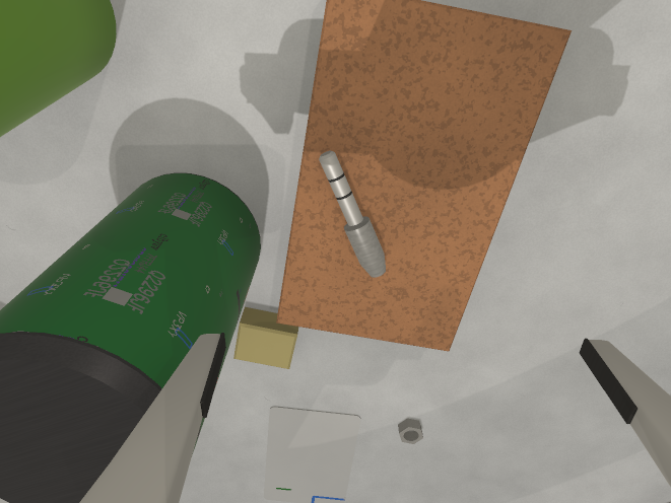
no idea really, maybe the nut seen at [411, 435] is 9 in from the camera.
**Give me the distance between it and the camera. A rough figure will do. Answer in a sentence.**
The z-distance from the camera to the nut seen at [411, 435] is 11 in.

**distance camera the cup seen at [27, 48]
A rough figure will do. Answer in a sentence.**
The camera is separated from the cup seen at [27, 48] by 5 in.

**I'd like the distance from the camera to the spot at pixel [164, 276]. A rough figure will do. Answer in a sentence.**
The camera sees the spot at pixel [164, 276] at a depth of 6 in.

